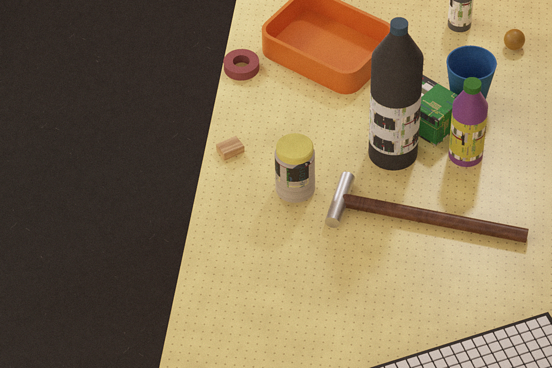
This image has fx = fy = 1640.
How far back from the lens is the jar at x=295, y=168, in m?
2.78 metres, roughly.

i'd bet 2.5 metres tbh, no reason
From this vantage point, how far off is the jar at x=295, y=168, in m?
Roughly 2.78 metres from the viewpoint.

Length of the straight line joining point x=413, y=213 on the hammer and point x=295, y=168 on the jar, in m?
It's about 0.22 metres.

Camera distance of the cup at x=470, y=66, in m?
Approximately 3.01 metres.

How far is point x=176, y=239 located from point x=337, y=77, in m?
My estimate is 0.98 metres.

